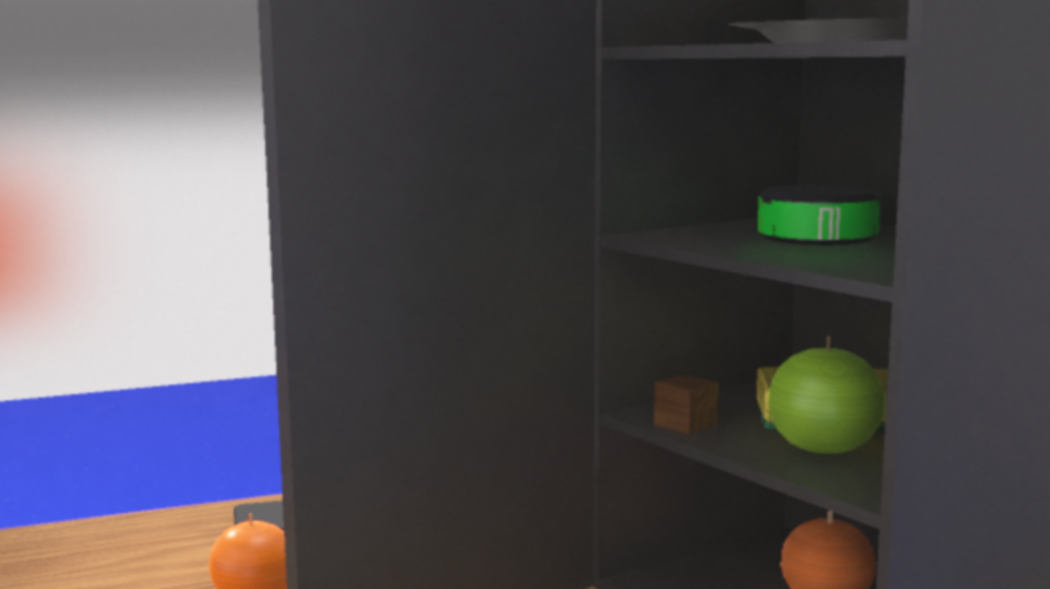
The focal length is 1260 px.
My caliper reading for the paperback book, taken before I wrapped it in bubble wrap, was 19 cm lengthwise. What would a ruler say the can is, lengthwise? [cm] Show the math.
Distance ~ 90.7 cm
Opposite edges: (759, 214), (878, 214)
Size in the image = 878 - 759 = 119 px
Physical size = distance * size in the image / focal length = 90.7 * 119 / 1260 = 8.6 cm
